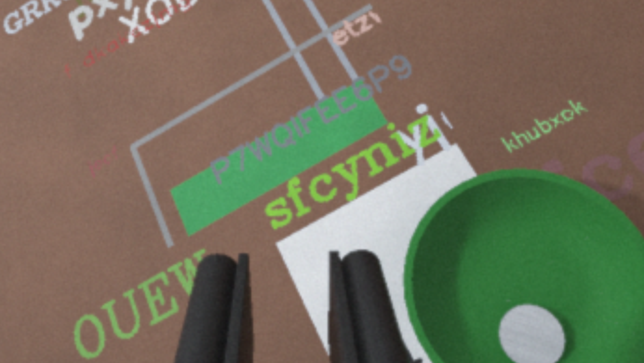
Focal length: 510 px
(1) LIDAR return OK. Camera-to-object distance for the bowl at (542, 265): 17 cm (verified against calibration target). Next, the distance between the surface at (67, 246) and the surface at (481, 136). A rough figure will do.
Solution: 17 cm
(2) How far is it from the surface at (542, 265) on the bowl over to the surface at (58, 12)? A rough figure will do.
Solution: 24 cm
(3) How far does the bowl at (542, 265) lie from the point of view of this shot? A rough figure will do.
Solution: 17 cm
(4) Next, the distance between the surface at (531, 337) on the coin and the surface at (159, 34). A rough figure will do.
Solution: 19 cm
